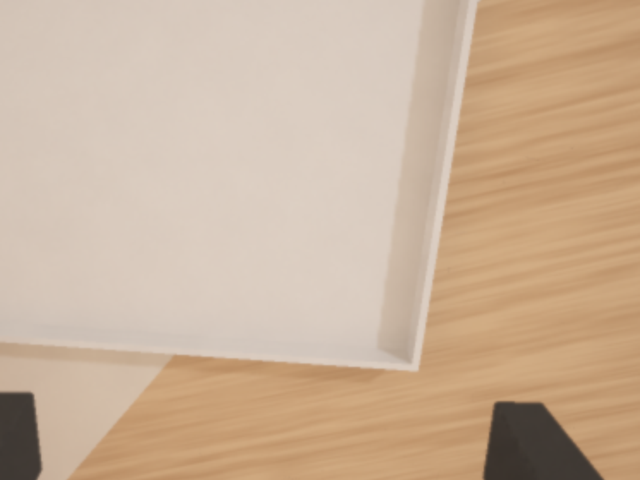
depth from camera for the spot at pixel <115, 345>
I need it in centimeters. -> I'd say 35 centimeters.
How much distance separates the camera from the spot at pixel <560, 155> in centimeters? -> I'd estimate 35.3 centimeters.
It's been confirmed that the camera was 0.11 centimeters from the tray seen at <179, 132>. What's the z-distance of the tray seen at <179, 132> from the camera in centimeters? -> 0.11 centimeters can't be right. It looks like about 33.3 centimeters.
